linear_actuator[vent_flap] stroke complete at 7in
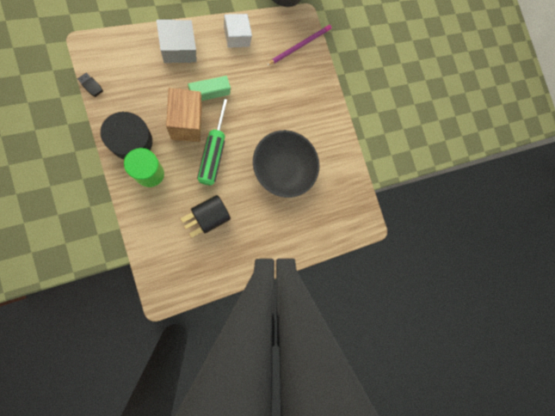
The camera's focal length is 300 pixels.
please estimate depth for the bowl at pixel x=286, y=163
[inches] 17in
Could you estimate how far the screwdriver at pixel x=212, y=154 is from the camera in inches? 15in
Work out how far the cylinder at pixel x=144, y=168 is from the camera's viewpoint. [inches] 13in
